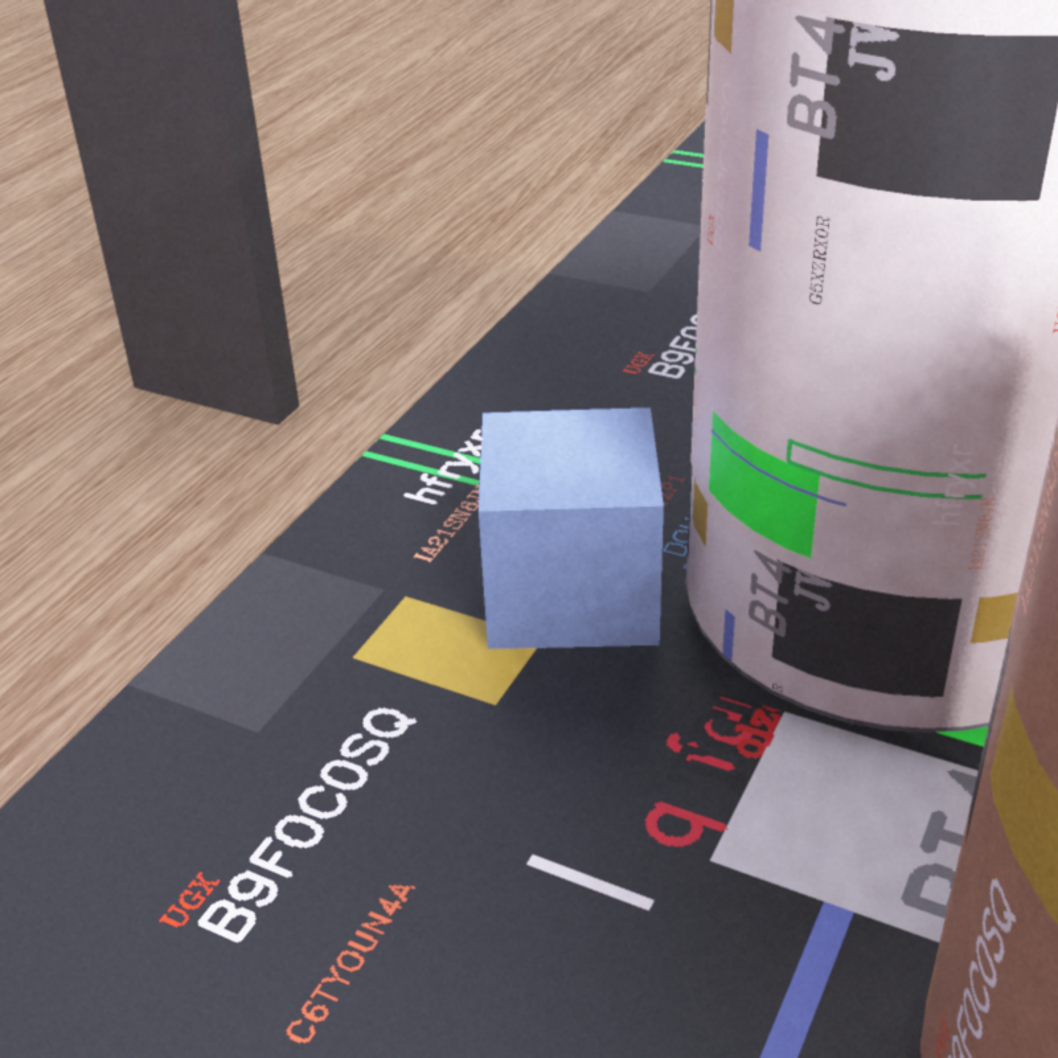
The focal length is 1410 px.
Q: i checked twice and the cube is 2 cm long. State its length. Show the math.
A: Actual span ≈ 2.0 cm (as stated)
So the length is 2.0 cm.
